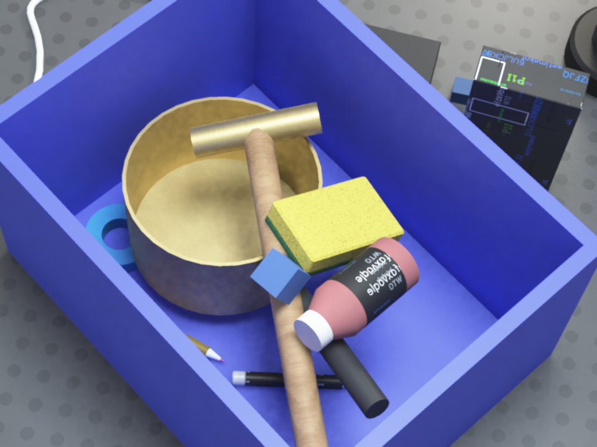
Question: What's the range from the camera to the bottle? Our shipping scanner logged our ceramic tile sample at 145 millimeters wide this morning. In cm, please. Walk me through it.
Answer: Real span ≈ 4.6 cm
Edges: (335, 273), (373, 319)
Span in pixels = √((373 - 335)² + (319 - 273)²) = 60 px
Focal length ≈ 1450 px
Distance = focal length × real span / span in pixels = 1450 × 4.6 / 60 = 111.2 cm
